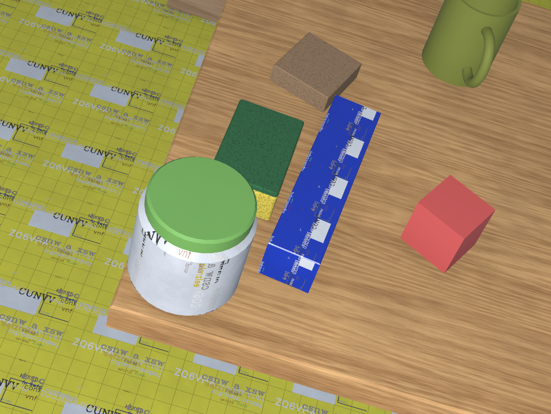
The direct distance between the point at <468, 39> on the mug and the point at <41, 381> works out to 105.5 cm.
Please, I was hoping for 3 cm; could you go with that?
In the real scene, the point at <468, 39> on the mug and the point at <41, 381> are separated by 105.5 cm, point to point.
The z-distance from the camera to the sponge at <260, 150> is 89.4 cm.
